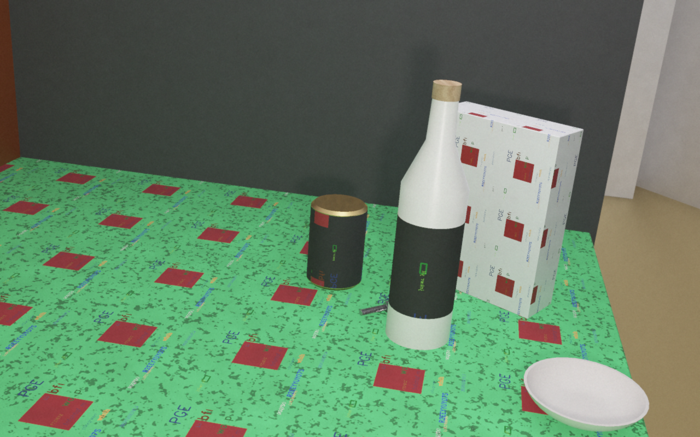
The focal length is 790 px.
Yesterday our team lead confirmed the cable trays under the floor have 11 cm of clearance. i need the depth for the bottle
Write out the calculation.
Real size ≈ 30.5 cm
Endpoints: (413, 348), (449, 80)
Size in pixels = sqrt((449 - 413)^2 + (348 - 80)^2) = 270 px
Distance = focal length * real size / size in pixels = 790 * 30.5 / 270 = 89.2 cm
